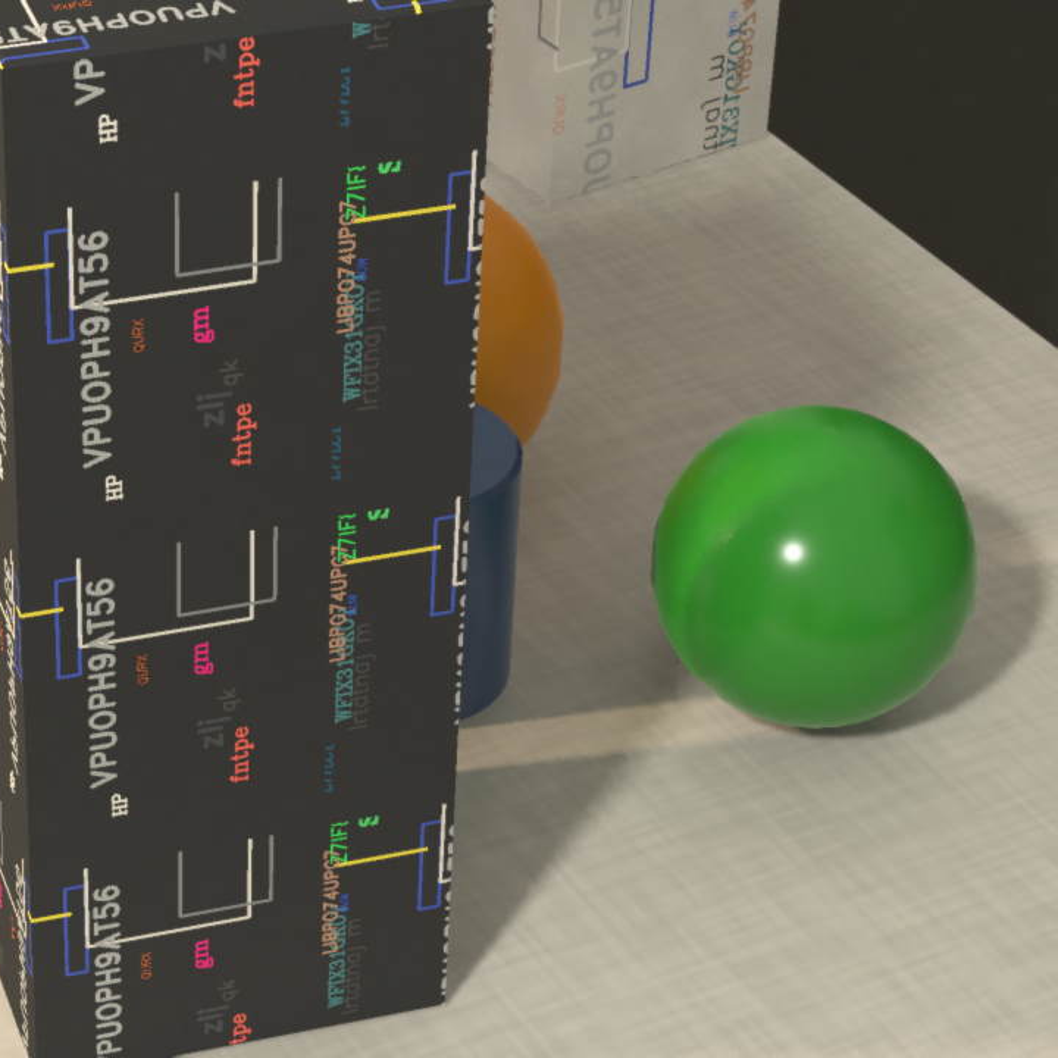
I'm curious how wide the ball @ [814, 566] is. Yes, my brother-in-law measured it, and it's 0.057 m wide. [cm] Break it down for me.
Real span ≈ 5.7 cm (given)
Answer: 5.7 cm
